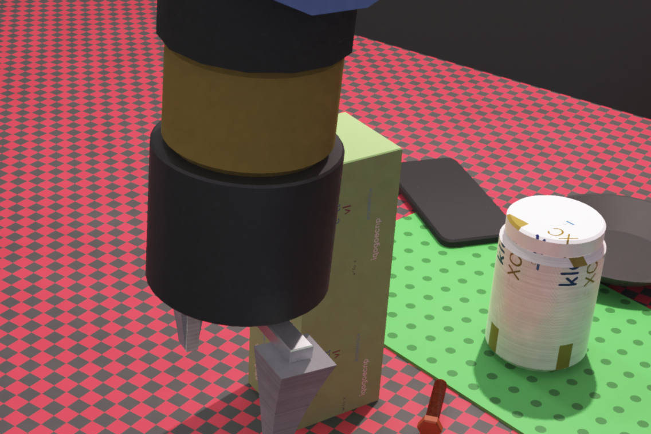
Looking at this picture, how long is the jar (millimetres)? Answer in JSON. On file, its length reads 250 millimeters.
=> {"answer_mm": 250}
